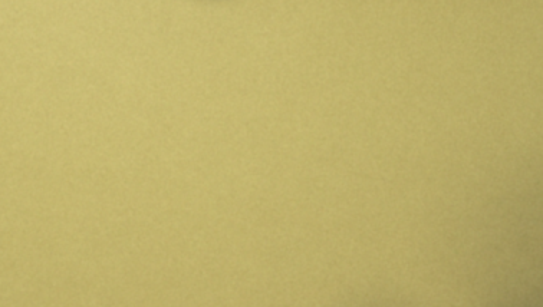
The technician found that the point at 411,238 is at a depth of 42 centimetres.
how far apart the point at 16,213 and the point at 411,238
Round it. 27 centimetres
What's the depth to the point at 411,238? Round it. 42 centimetres
